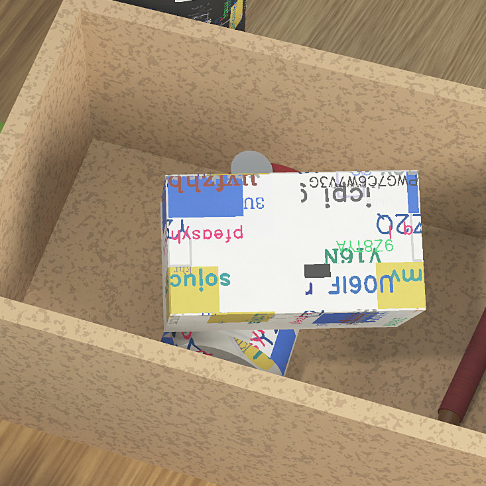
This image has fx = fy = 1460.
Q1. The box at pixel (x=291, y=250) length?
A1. about 12 cm

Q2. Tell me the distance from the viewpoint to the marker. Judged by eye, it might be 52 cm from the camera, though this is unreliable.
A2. about 78.1 cm

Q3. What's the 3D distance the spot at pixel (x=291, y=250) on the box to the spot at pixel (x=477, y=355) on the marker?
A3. about 16.5 cm

